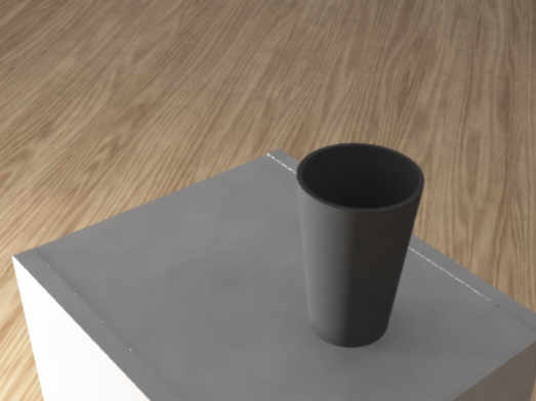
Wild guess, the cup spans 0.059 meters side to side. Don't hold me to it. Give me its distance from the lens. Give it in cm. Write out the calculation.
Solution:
Actual size ≈ 6.1 cm
Edge pixels: (302, 245), (408, 245)
Size in the image = 408 − 302 = 106 px
Focal length ≈ 850 px
Distance = focal length × actual size ÷ size in the image = 850 × 6.1 ÷ 106 = 48.9 cm
